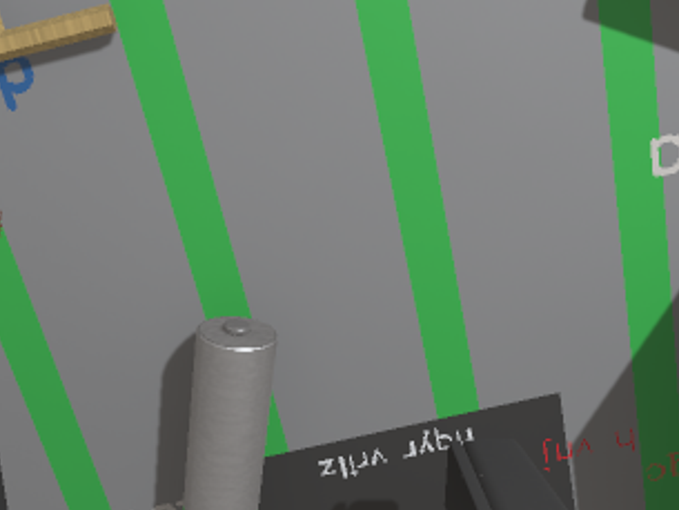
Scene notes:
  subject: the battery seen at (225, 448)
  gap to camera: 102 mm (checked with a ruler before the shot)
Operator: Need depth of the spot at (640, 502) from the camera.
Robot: Roughly 125 mm
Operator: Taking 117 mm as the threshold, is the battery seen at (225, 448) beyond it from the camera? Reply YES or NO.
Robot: NO
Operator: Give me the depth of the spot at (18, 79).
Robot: Roughly 96 mm
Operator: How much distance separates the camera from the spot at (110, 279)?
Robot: Roughly 105 mm
